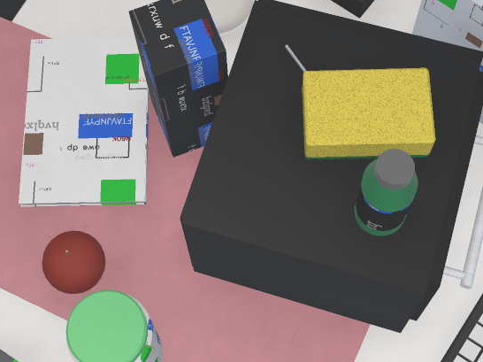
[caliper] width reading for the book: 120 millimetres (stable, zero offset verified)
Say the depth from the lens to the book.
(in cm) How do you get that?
Actual span ≈ 12.0 cm (from the question)
Edge pixels: (25, 121), (148, 121)
Span in the image = 148 − 25 = 123 px
Focal length ≈ 970 px
Distance from the camera = focal length × actual span / span in the image = 970 × 12.0 / 123 = 94.6 cm
